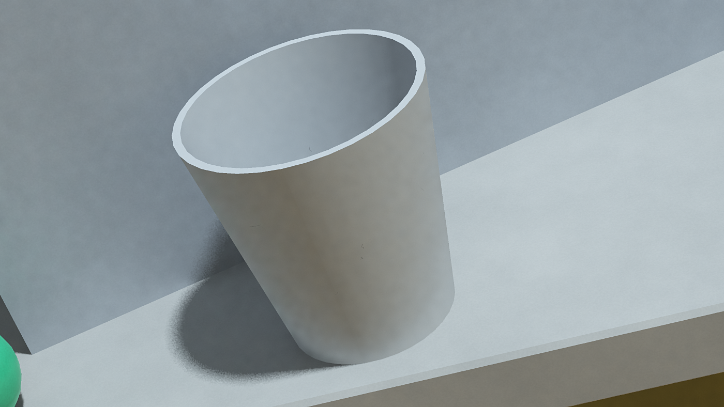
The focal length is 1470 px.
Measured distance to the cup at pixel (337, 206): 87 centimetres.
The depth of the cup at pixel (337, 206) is 87 centimetres.
